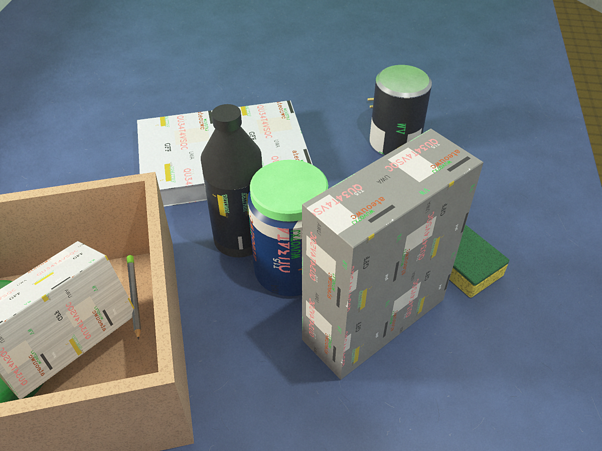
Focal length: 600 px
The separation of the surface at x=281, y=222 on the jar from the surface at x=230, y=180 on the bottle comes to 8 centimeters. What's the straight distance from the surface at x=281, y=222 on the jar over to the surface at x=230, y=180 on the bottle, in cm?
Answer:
8 centimeters
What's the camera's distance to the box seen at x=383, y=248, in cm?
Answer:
50.3 centimeters
